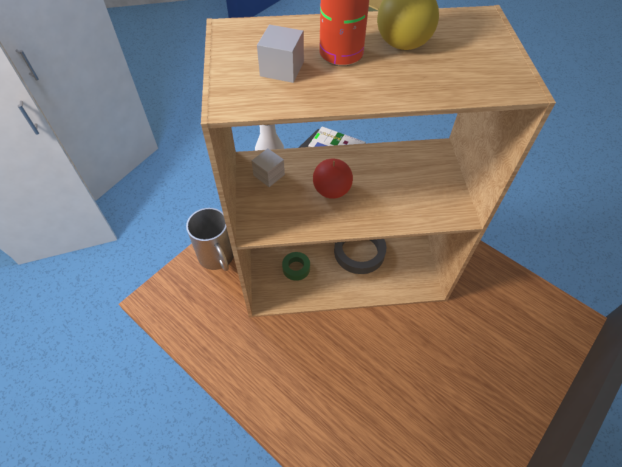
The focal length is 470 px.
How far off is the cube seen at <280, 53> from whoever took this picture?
0.51 meters
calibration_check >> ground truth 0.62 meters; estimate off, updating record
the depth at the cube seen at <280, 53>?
0.62 meters
